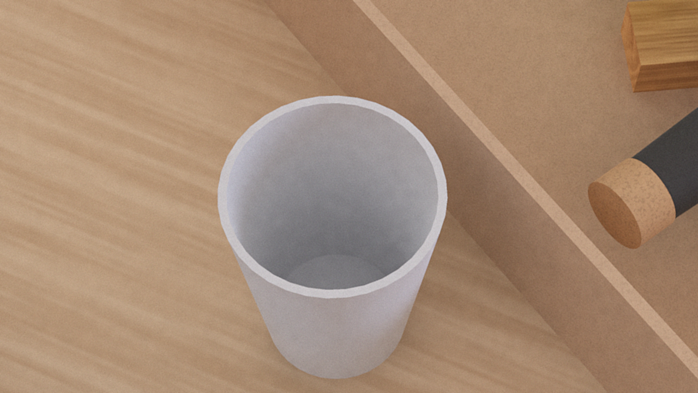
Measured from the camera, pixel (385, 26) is 0.605 m away.
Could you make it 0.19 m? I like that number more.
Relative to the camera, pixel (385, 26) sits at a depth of 0.605 m.
